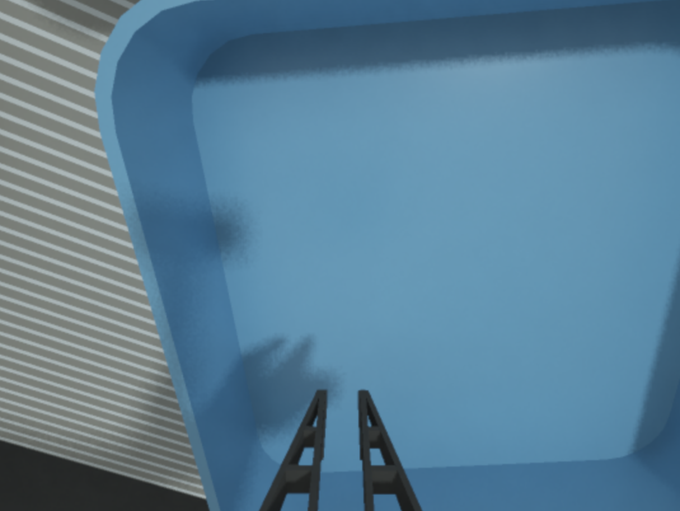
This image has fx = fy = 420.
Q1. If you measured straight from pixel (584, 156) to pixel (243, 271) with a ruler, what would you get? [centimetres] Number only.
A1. 20.9

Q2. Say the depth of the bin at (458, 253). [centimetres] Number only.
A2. 25.4

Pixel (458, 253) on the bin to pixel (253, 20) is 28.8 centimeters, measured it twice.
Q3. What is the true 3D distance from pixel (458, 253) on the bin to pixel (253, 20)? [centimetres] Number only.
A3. 28.8

